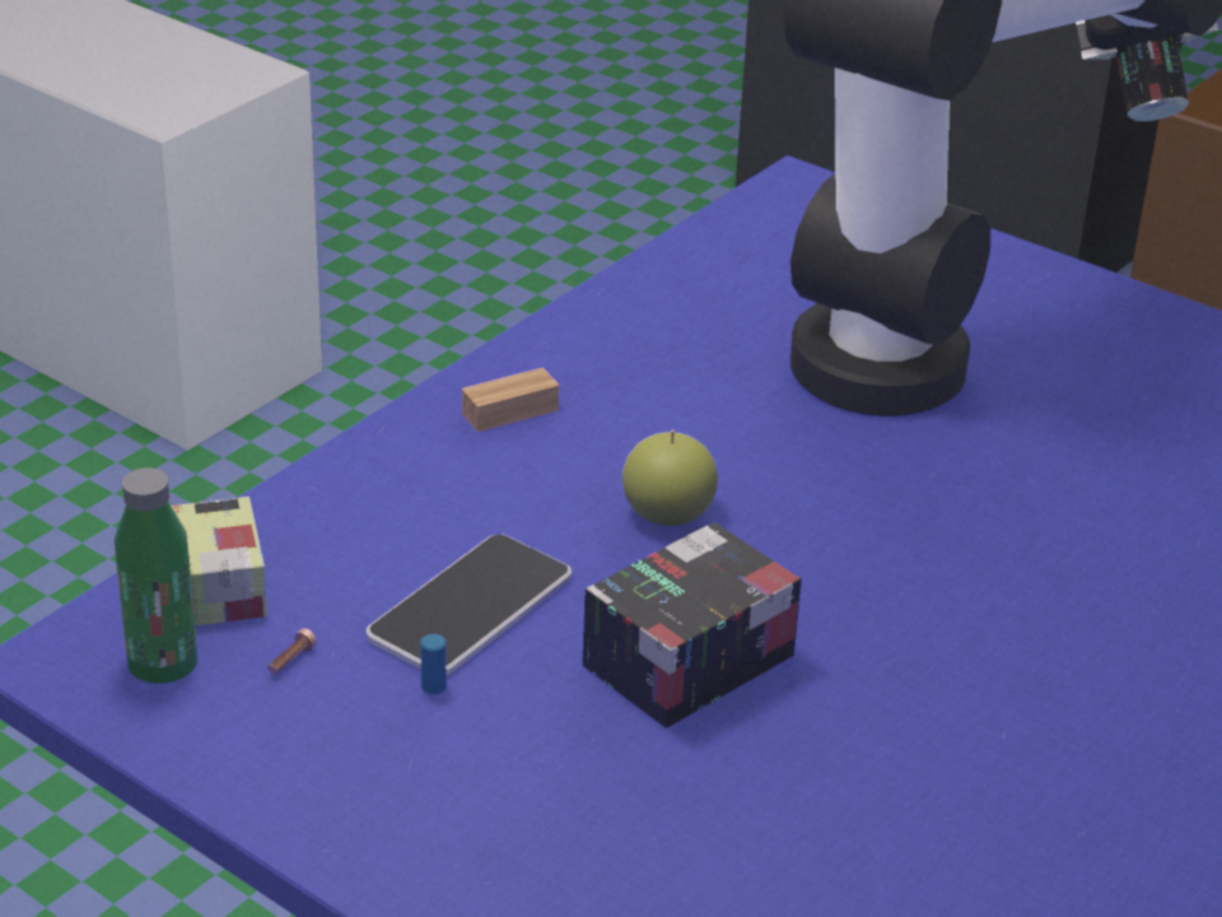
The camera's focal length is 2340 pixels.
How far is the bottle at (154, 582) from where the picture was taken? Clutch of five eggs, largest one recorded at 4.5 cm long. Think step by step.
Real span ≈ 4.7 cm
Endpoints: (119, 579), (190, 572)
Apparent span = √((190 − 119)² + (579 − 572)²) = 71 px
Depth = focal length × real span / apparent span = 2340 × 4.7 / 71 = 154.9 cm
